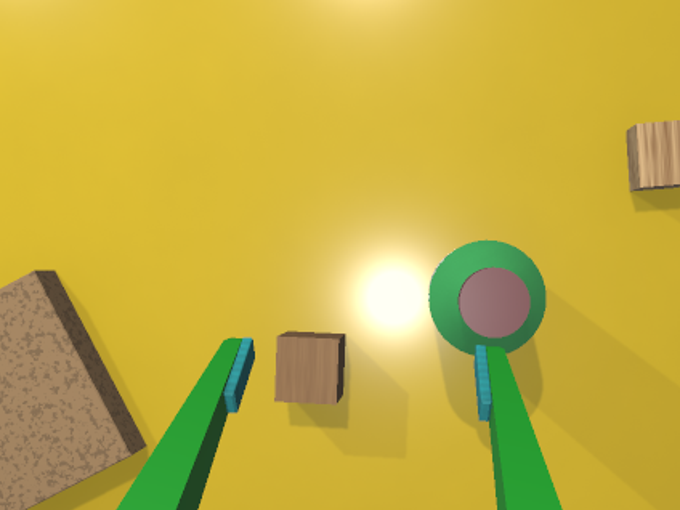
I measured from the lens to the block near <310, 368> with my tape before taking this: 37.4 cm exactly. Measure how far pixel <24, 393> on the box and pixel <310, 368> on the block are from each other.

roughly 17.1 cm

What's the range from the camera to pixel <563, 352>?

roughly 38.4 cm

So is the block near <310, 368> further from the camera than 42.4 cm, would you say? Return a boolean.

false

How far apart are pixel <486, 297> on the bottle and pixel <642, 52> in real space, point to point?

roughly 20.8 cm

